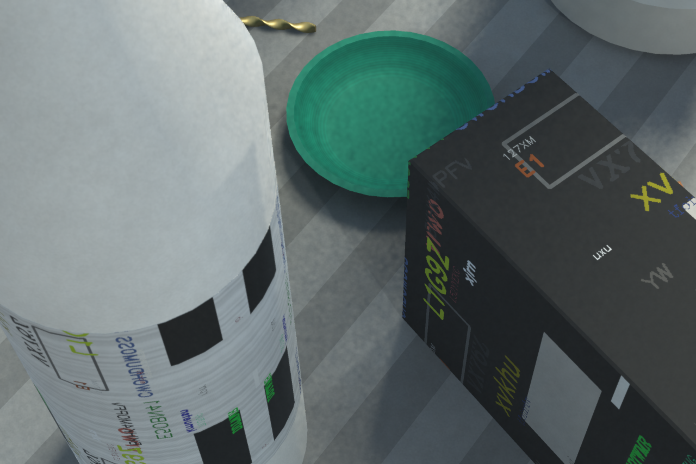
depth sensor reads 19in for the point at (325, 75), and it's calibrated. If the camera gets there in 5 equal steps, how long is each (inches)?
3.8in
